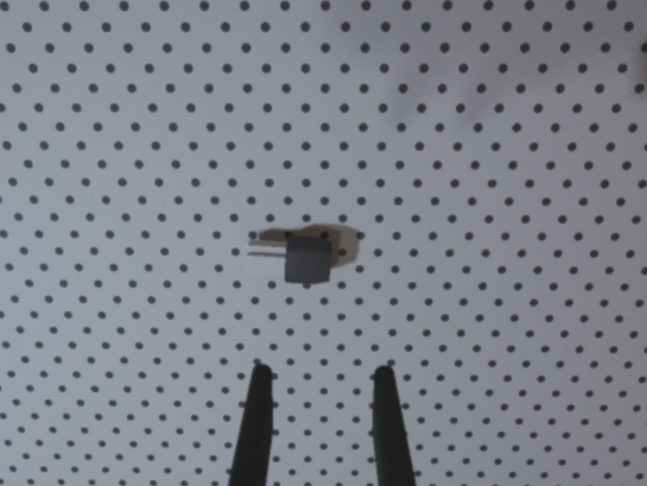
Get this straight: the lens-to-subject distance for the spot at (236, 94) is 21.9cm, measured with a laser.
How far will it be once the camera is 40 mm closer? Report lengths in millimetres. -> 179
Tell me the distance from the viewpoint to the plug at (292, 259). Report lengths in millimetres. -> 225
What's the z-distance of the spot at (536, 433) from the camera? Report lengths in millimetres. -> 266
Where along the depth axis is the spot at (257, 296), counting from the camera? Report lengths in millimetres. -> 245
